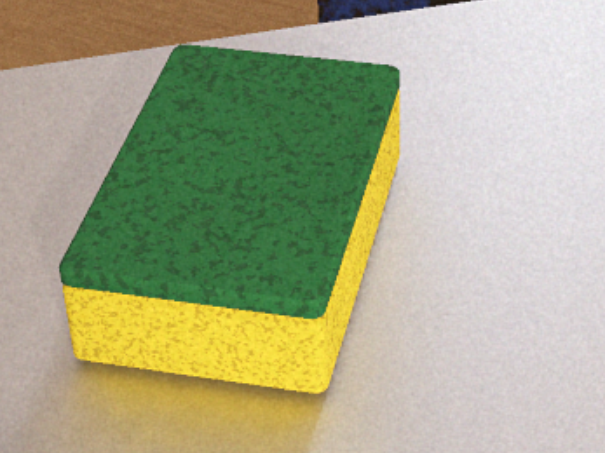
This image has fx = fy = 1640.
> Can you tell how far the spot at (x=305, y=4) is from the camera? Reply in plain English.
That's 2.595 meters.
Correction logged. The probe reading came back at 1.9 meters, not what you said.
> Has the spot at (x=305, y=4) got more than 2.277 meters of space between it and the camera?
No
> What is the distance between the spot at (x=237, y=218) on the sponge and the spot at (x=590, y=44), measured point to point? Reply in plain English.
Straight line: 0.122 meters.
